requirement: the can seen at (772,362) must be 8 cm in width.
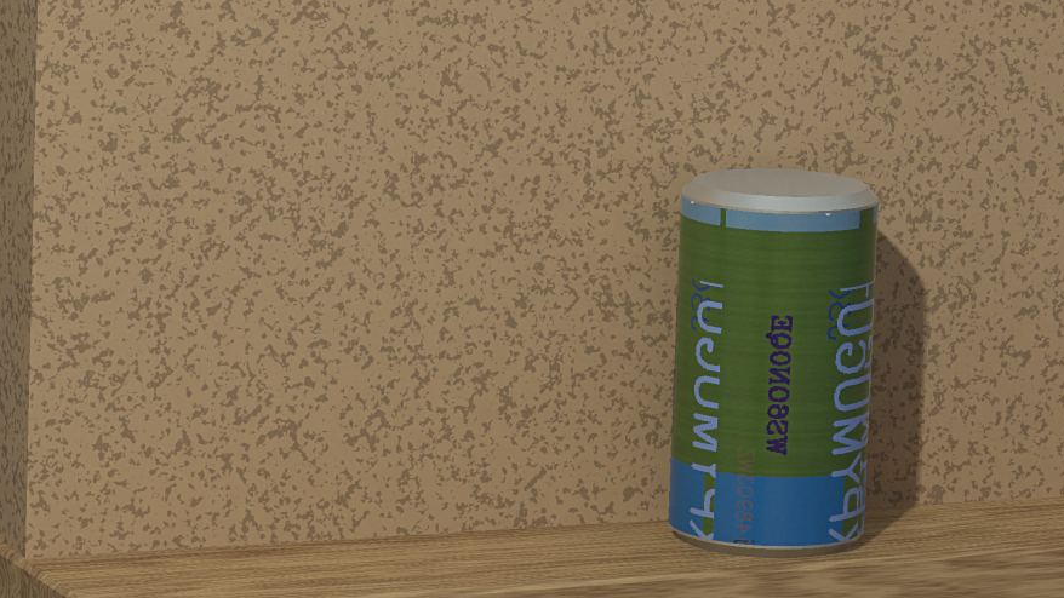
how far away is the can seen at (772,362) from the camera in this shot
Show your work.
Physical span ≈ 6.5 cm
Edges: (675, 359), (871, 367)
Span in pixels = √((871 - 675)² + (367 - 359)²) = 196 px
Focal length ≈ 5760 px
Depth = focal length × physical span / span in pixels = 5760 × 6.5 / 196 = 191.0 cm
